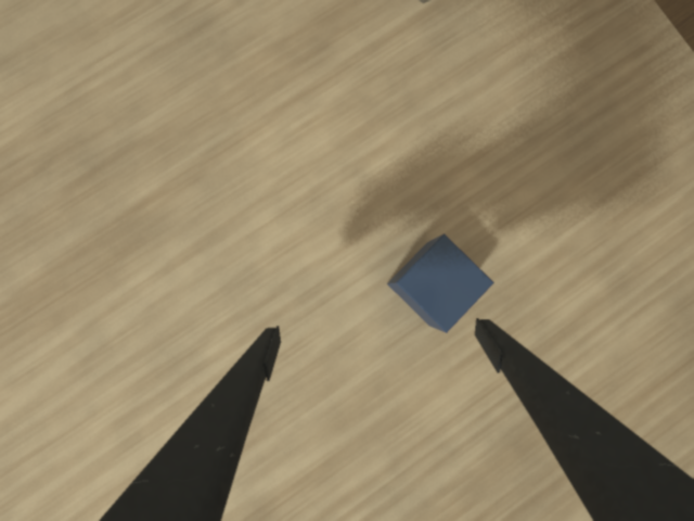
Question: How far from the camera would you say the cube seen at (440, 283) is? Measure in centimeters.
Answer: Around 20.3 cm.

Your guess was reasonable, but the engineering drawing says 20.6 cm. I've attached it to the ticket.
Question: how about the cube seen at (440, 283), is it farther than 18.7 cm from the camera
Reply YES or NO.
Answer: YES.

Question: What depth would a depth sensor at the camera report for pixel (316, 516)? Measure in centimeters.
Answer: Around 23.3 cm.

